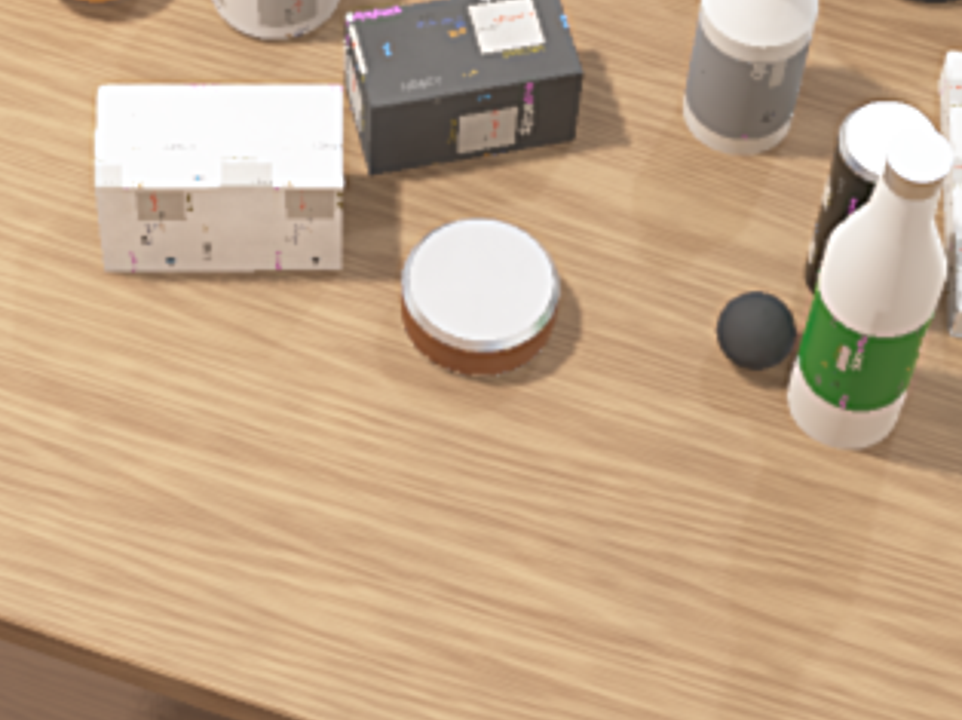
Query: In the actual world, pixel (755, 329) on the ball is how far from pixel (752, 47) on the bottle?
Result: 0.15 m
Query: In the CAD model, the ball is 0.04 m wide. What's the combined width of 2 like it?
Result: 0.08 m
